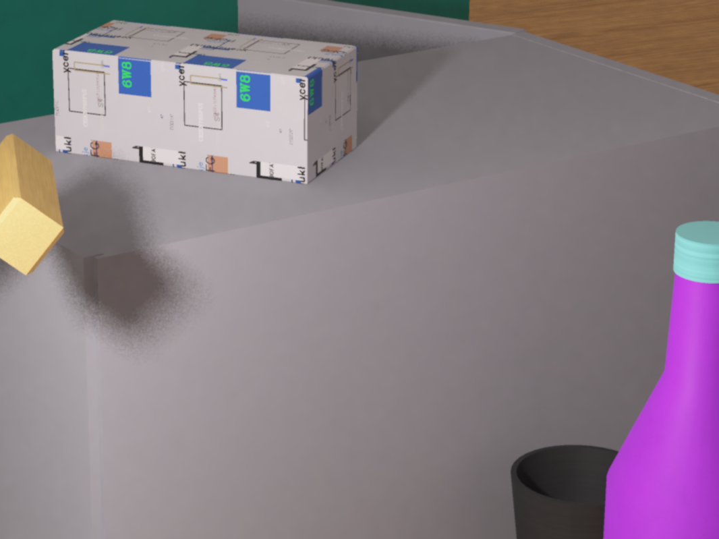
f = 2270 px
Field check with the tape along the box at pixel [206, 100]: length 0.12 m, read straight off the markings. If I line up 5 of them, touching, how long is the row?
That would be 0.6 m.
